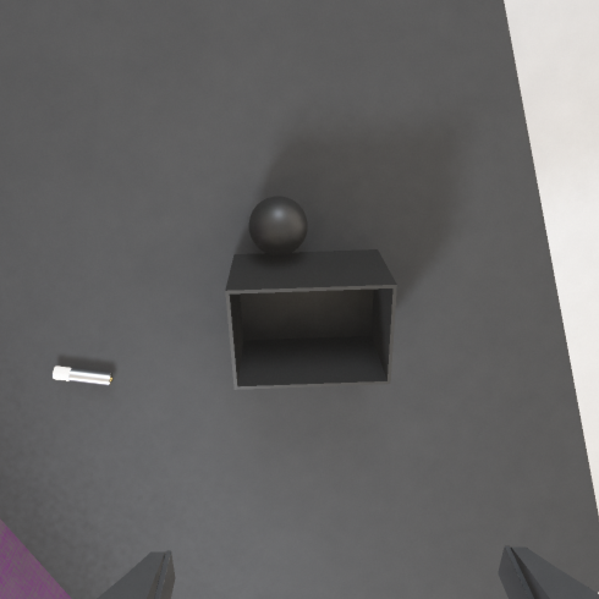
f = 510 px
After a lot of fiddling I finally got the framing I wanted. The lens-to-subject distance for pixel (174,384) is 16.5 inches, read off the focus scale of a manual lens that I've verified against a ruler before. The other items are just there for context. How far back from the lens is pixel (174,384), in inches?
Pixel (174,384) has a depth from the camera of 16.5 inches.
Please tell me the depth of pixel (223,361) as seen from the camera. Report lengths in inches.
The z-distance from the camera to pixel (223,361) is 16.2 inches.
